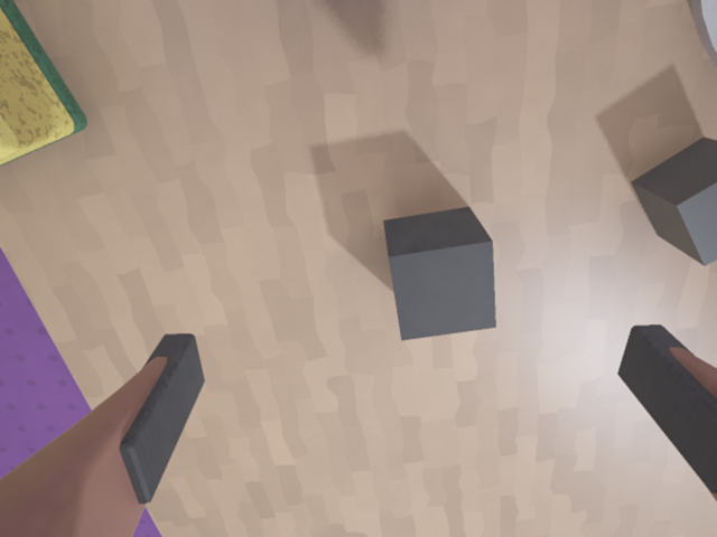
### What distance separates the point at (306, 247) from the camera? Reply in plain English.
The depth of the point at (306, 247) is 15.4 cm.

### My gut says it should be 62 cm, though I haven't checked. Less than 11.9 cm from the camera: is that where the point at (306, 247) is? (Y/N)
N.

